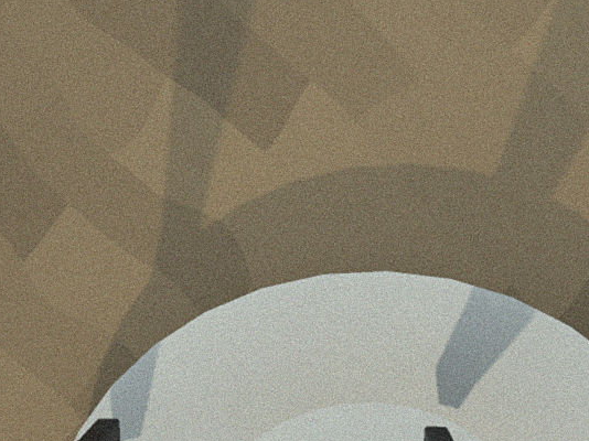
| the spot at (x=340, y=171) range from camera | 14 cm. |
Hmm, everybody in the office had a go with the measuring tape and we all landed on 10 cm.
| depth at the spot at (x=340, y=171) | 10 cm. |
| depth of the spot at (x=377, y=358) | 9.5 cm. |
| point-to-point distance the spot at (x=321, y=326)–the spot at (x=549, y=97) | 6 cm. |
